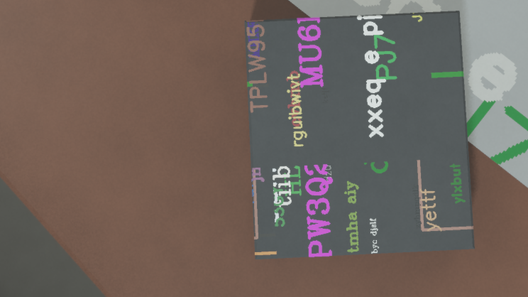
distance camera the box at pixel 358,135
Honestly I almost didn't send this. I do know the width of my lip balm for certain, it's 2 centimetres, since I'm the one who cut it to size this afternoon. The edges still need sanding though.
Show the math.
Physical size ≈ 7.3 cm
Opposite edges: (250, 140), (466, 129)
Size in pixels = sqrt((466 - 250)^2 + (140 - 129)^2) = 216 px
Focal length ≈ 1080 px
Depth = focal length * physical size / size in pixels = 1080 * 7.3 / 216 = 36.5 cm
